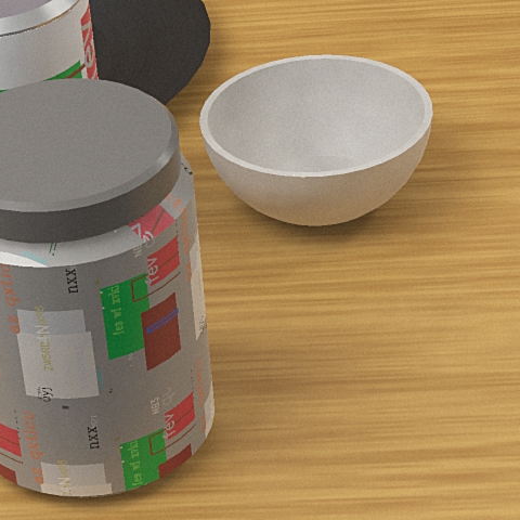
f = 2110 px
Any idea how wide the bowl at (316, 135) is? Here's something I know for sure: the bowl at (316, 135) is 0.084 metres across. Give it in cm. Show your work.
Physical size ~ 8.4 cm (your figure)
No estimate is needed, so the answer is 8.4 cm.
